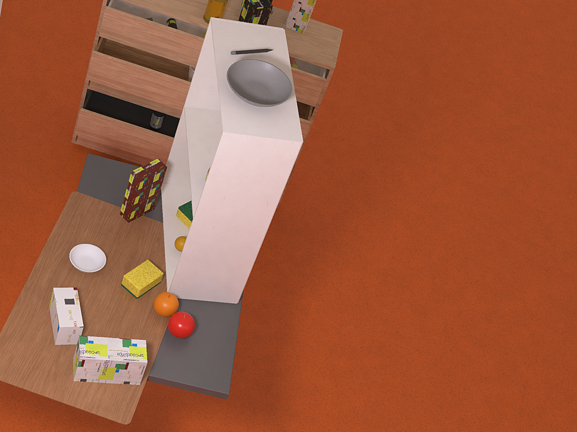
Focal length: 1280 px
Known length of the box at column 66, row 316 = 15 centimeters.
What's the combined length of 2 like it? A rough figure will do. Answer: 30 centimeters
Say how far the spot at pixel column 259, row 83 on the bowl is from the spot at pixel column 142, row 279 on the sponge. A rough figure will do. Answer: About 66 centimeters
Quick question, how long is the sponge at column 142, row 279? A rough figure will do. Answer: About 11 centimeters
